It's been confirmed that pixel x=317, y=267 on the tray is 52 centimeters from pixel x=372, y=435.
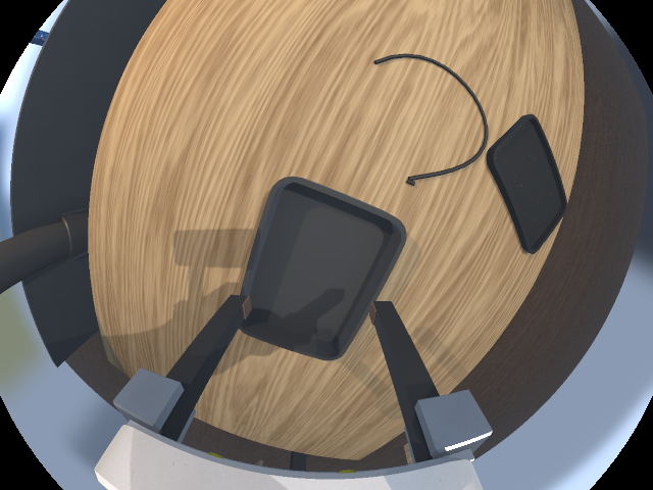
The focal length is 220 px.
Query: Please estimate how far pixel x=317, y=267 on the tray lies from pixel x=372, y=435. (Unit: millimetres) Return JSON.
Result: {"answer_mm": 520}
